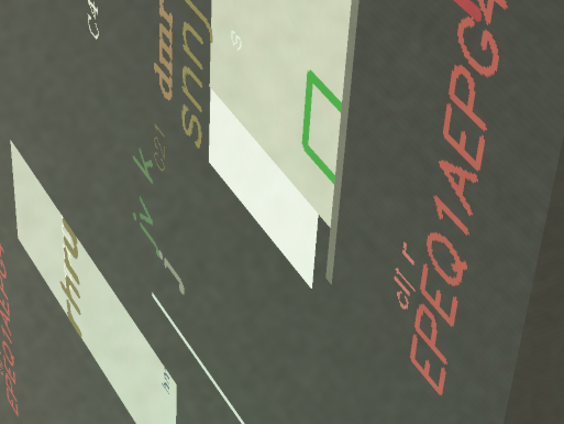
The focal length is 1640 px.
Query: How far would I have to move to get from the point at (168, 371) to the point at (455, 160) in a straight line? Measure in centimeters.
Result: 7.7
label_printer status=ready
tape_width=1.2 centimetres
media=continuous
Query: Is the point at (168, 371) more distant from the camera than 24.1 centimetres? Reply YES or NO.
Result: NO
